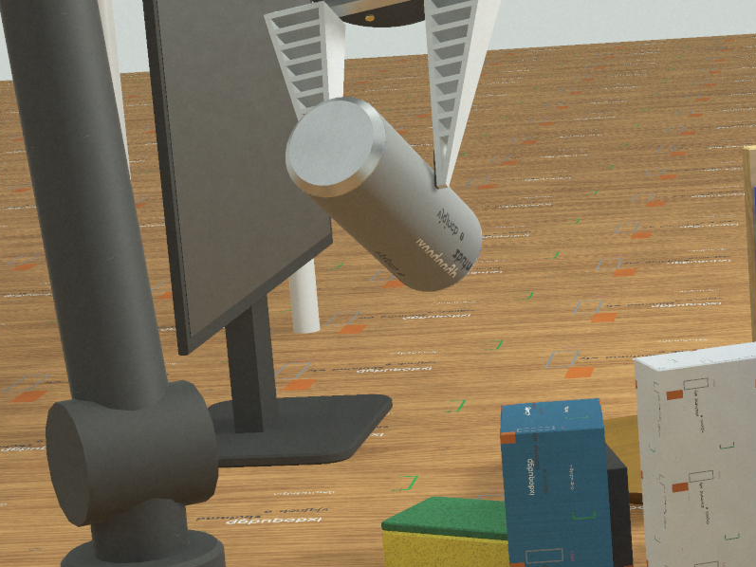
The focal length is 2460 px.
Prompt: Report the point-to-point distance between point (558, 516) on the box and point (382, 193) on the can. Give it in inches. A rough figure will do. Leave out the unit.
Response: 15

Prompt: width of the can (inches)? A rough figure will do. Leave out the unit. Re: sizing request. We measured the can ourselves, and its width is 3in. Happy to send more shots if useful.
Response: 3

